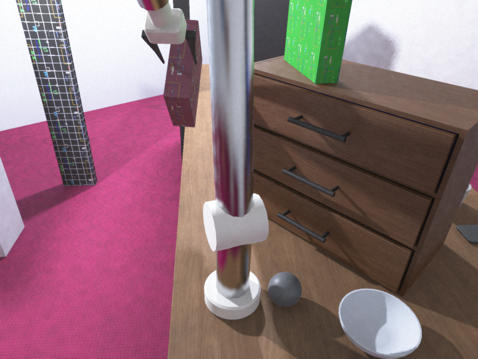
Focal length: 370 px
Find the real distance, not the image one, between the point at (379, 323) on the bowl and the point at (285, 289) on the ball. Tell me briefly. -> Around 0.19 m.
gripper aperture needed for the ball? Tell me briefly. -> Close to 0.06 m.
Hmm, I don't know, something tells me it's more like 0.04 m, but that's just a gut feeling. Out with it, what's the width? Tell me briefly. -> Approximately 0.06 m.
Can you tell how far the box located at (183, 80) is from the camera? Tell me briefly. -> 0.85 m from the camera.
